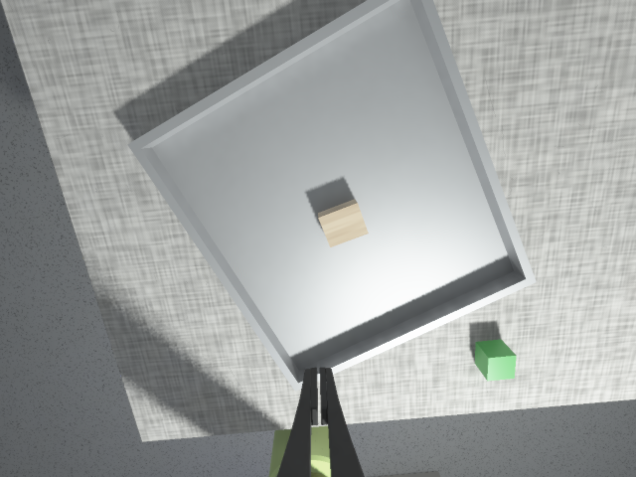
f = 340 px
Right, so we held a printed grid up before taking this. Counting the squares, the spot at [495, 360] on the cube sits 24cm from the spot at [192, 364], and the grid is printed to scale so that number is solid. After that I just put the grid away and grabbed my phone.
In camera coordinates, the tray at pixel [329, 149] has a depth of 22.5cm.
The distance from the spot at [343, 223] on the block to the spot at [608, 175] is 19.1cm.
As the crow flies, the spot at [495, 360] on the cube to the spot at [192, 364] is 24cm.
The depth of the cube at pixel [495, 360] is 25.5cm.
